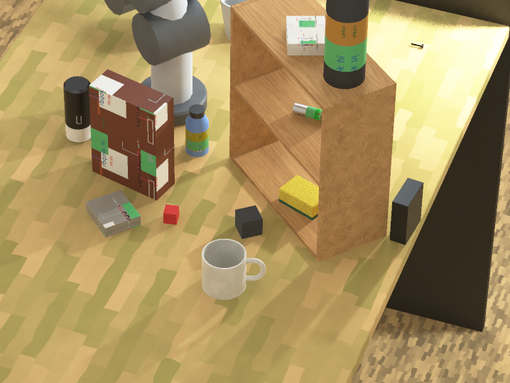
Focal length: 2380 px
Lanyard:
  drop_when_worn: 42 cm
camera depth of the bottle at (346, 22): 419 cm
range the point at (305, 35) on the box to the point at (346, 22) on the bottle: 19 cm
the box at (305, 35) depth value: 436 cm
